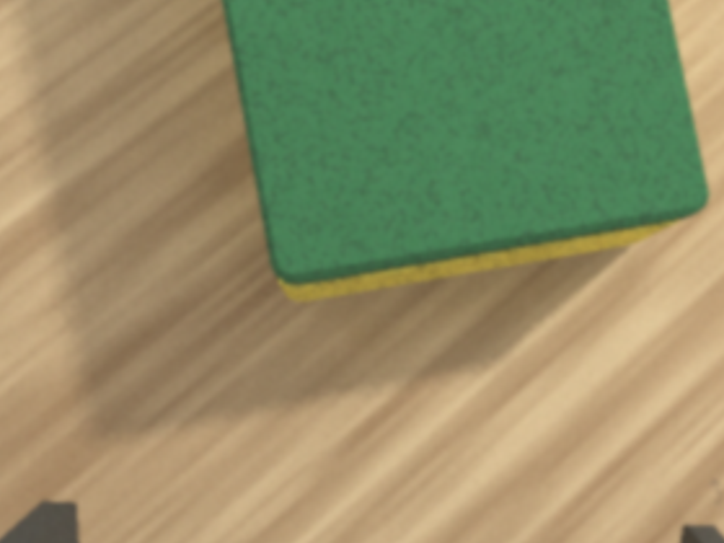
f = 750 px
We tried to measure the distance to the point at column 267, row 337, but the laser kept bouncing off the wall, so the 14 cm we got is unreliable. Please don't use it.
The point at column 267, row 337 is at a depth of 12 cm.
